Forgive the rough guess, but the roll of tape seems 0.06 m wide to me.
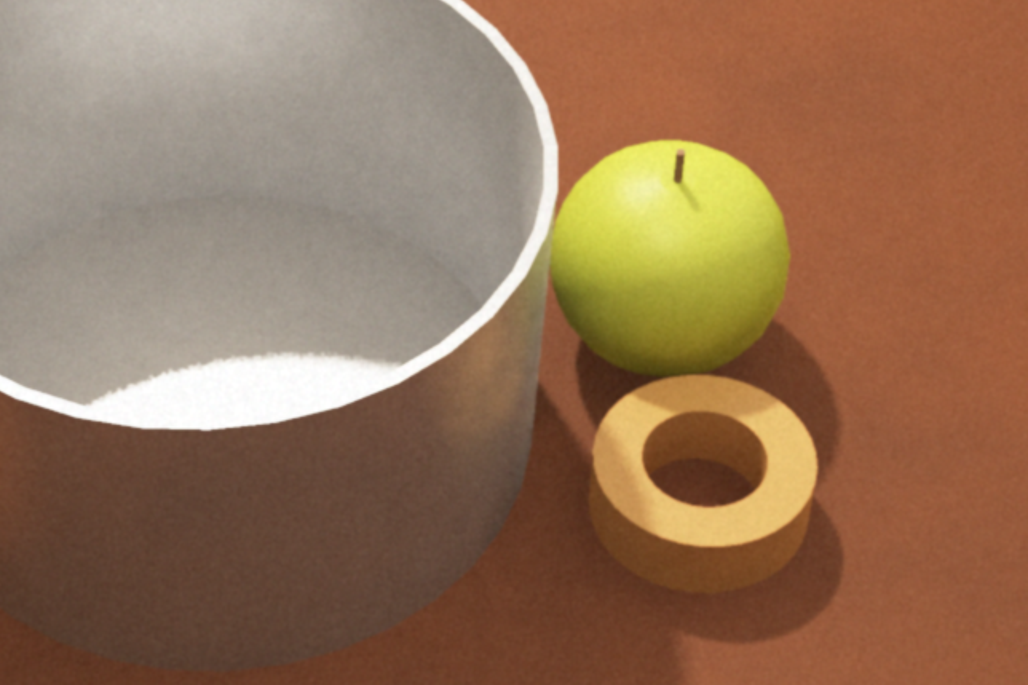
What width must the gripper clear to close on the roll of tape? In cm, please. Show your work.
Depth ~ 72.5 cm
Edge pixels: (592, 468), (812, 499)
Span in the image = sqrt((812 - 592)**2 + (499 - 468)**2) = 222 px
Focal length ~ 2880 px
Physical span = depth * span in the image / focal length = 72.5 * 222 / 2880 = 5.6 cm
